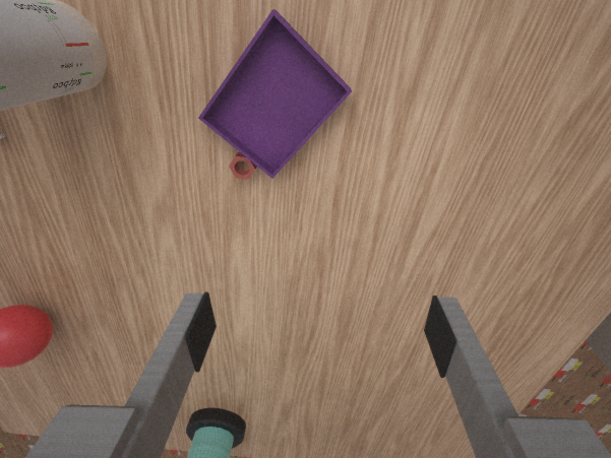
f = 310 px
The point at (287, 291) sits 34.8 centimetres from the camera.
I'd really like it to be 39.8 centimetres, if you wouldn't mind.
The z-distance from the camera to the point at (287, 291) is 34.8 centimetres.
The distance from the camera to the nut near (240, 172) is 26.9 centimetres.
